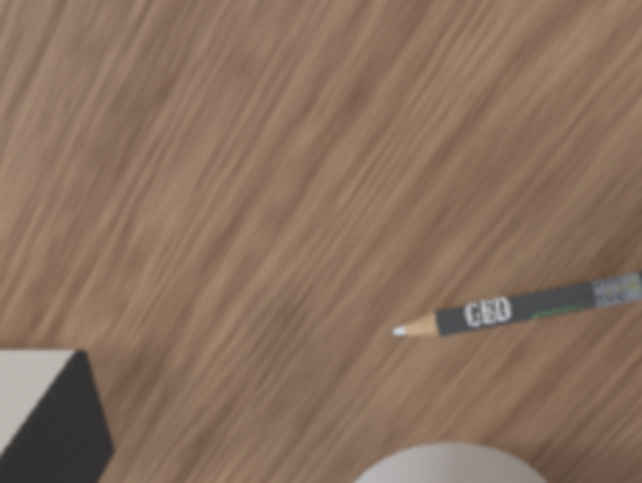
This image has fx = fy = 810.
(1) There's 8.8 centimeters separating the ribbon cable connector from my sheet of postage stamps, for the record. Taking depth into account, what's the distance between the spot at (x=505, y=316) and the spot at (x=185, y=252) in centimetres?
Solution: around 7.7 cm
